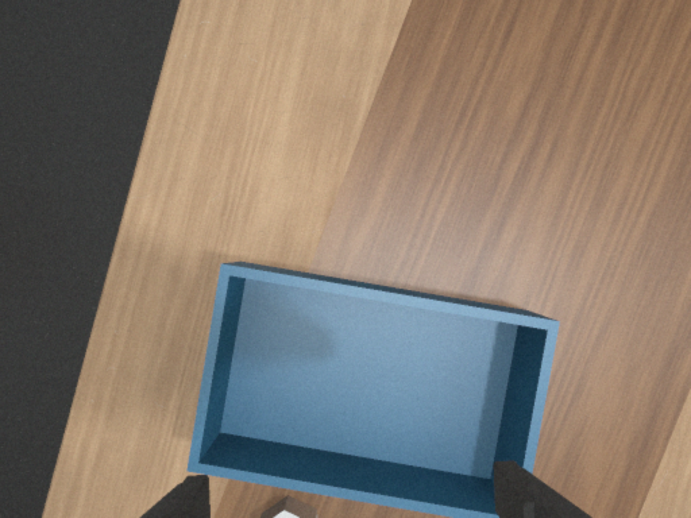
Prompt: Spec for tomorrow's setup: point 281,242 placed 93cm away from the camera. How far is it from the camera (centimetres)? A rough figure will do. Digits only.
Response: 29

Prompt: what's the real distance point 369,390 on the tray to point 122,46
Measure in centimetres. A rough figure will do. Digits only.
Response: 115

